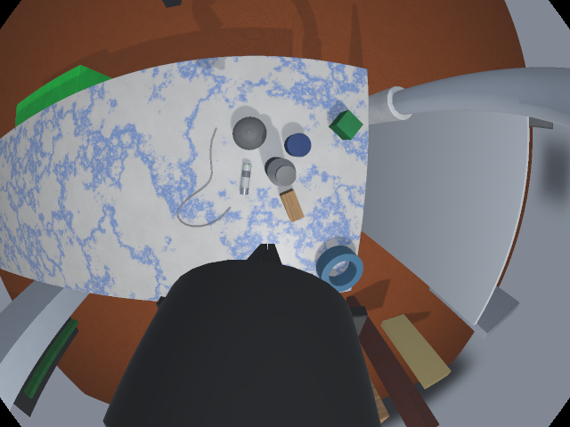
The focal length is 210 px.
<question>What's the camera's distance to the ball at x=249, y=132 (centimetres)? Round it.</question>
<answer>approximately 36 centimeters</answer>
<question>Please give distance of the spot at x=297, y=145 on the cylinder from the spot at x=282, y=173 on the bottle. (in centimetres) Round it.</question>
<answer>approximately 12 centimeters</answer>
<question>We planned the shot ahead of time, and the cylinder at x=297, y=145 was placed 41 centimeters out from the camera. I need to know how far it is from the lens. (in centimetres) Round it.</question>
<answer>41 centimeters</answer>
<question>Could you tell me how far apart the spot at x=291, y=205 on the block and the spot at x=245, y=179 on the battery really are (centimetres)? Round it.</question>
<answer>approximately 11 centimeters</answer>
